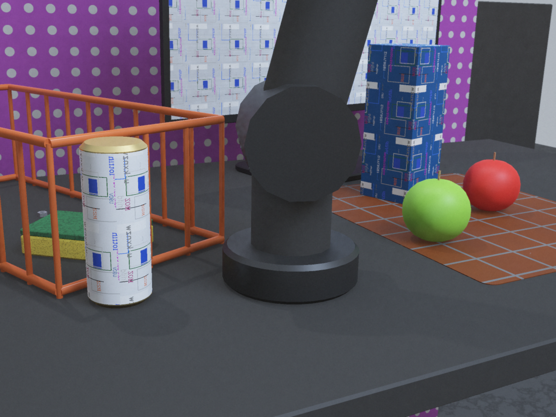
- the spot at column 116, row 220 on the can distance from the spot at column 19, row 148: 113 mm
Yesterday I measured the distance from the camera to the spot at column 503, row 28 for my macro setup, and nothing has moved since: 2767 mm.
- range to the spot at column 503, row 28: 2767 mm
